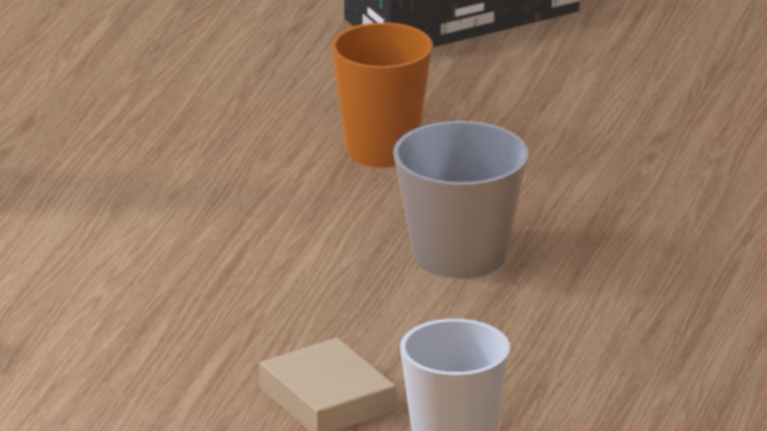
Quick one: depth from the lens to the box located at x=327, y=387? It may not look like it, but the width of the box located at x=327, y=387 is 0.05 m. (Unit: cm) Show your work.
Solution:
Physical size ≈ 5.0 cm (your figure)
Edges: (277, 402), (377, 371)
Apparent size = √((377 − 277)² + (402 − 371)²) = 105 px
Focal length ≈ 4220 px
Depth = focal length × physical size / apparent size = 4220 × 5.0 / 105 = 201.0 cm
